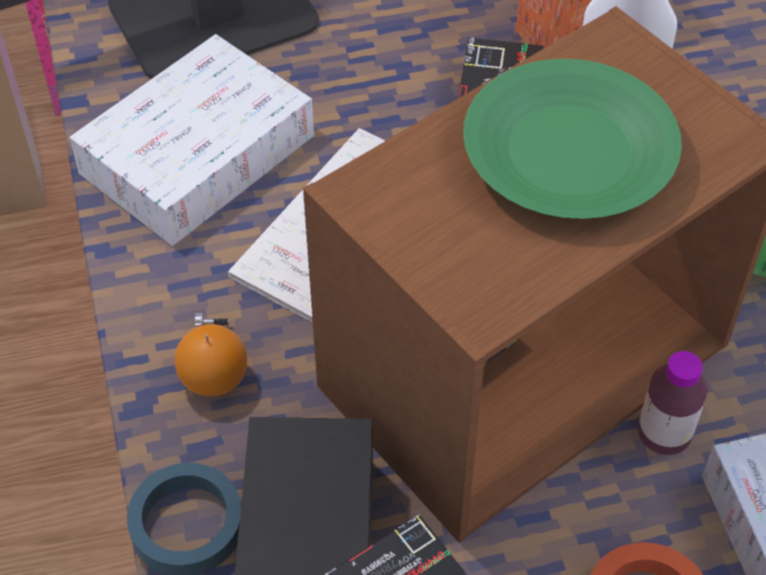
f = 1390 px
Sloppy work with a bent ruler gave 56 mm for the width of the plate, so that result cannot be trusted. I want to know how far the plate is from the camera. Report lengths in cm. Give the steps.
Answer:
Physical size ≈ 17.5 cm
Edge pixels: (463, 138), (680, 138)
Size in pixels = 680 - 463 = 217 px
Distance from the camera = focal length × physical size / size in pixels = 1390 × 17.5 / 217 = 112.1 cm
